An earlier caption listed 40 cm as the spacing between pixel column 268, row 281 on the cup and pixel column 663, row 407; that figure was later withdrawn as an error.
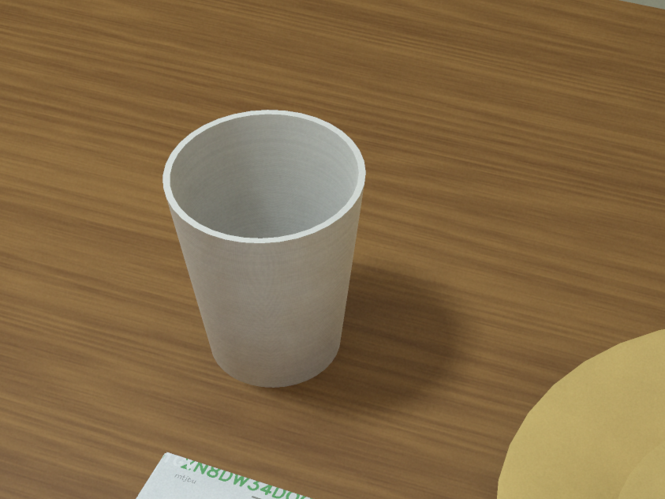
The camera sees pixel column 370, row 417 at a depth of 81.5 cm.
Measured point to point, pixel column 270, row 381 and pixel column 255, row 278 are 7.6 cm apart.
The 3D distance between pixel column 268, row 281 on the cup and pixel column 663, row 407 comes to 18.8 cm.
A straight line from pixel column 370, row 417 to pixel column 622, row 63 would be 29.5 cm long.
